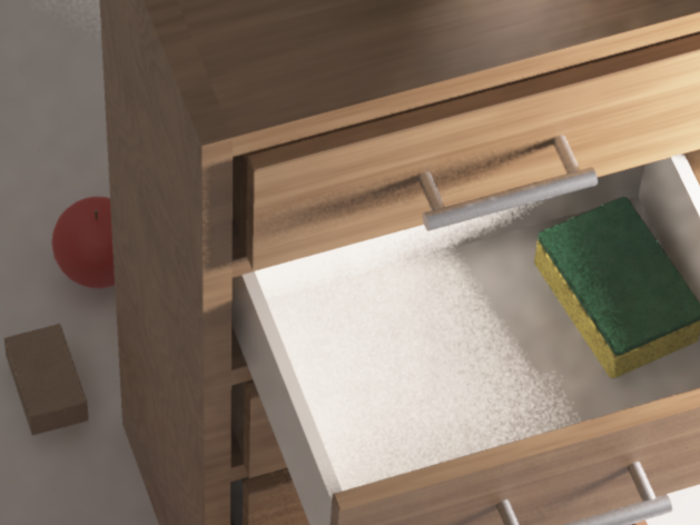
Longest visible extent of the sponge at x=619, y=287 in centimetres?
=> 10
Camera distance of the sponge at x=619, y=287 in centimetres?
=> 189
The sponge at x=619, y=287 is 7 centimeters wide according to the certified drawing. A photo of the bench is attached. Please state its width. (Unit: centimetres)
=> 7
